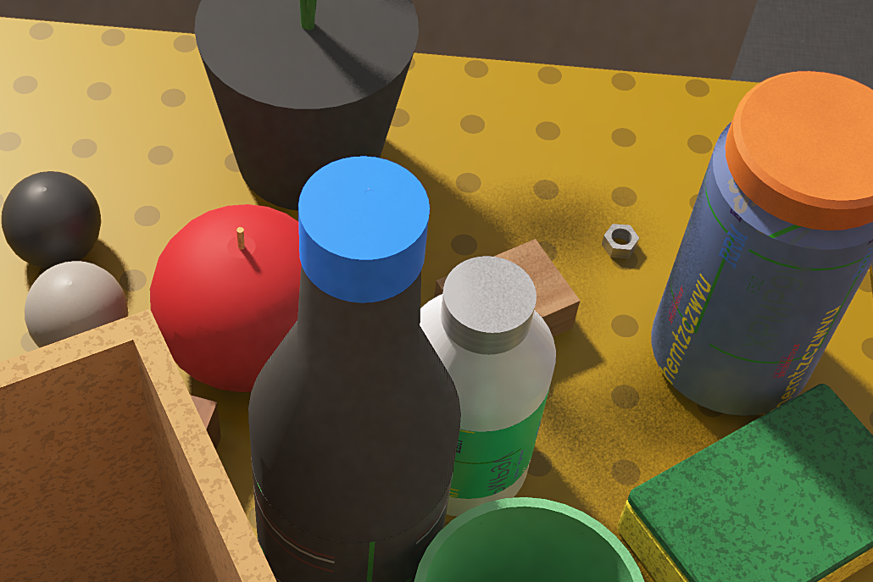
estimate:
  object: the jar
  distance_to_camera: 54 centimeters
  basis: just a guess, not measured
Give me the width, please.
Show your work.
Distance ≈ 50.4 cm
Endpoints: (696, 198), (859, 287)
Size in the image = √((859 − 696)² + (287 − 198)²) = 186 px
Focal length ≈ 1460 px
Real size = distance × size in the image / focal length = 50.4 × 186 / 1460 = 6.4 cm
